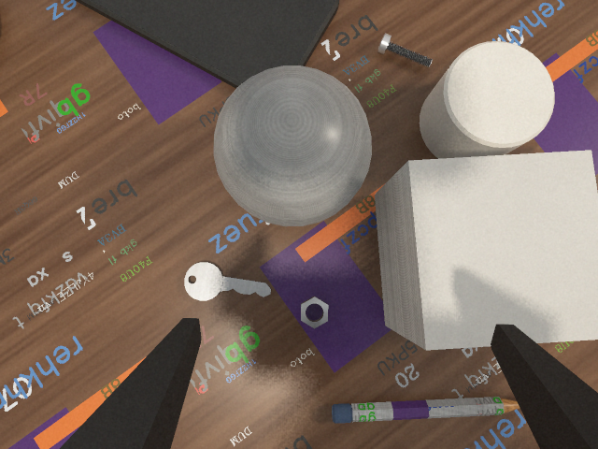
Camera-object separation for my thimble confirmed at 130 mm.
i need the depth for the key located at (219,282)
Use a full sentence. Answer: The z-distance from the camera to the key located at (219,282) is 201 mm.
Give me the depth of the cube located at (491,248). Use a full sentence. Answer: The cube located at (491,248) has a depth from the camera of 142 mm.
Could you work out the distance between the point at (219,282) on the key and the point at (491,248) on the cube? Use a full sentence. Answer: The straight-line distance between the point at (219,282) on the key and the point at (491,248) on the cube is 121 mm.
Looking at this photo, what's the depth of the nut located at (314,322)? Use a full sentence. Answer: Seen from the camera, the nut located at (314,322) lies at a depth of 195 mm.
